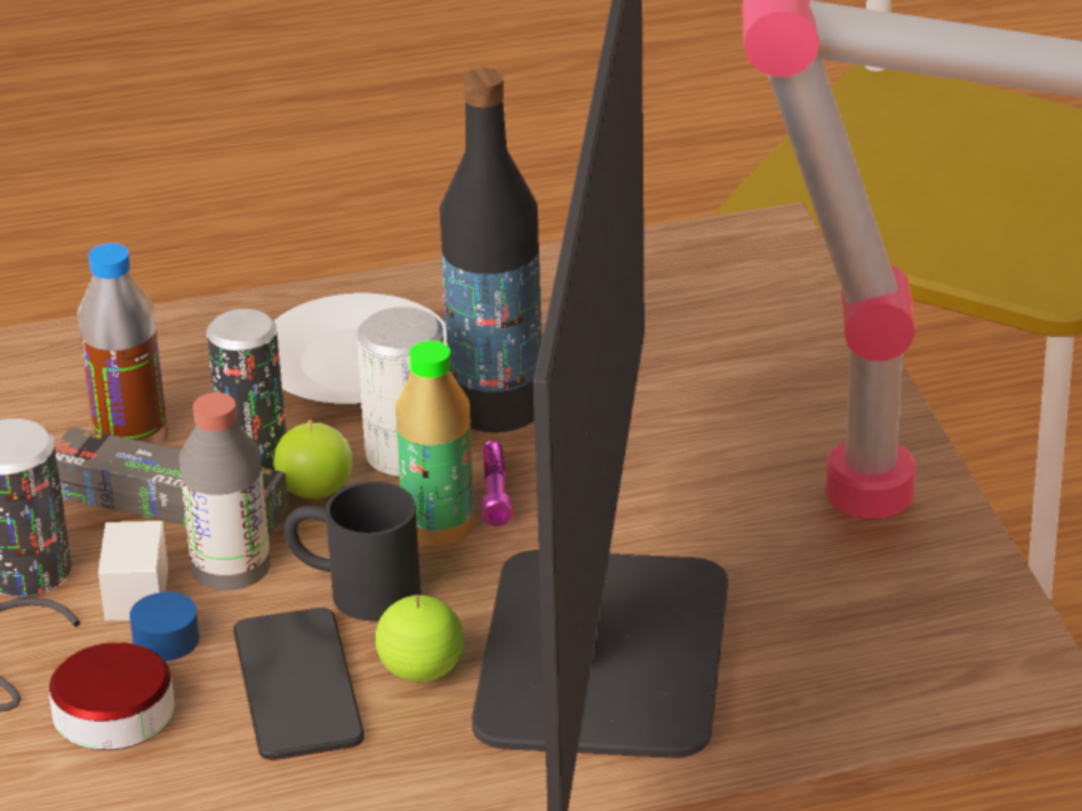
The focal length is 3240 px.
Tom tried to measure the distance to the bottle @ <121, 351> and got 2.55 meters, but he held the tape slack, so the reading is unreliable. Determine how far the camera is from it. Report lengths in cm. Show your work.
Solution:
Real span ≈ 16.1 cm
Opposite edges: (107, 243), (131, 438)
Span in the image = √((131 - 107)² + (438 - 243)²) = 196 px
Depth = focal length × real span / span in the image = 3240 × 16.1 / 196 = 266.1 cm
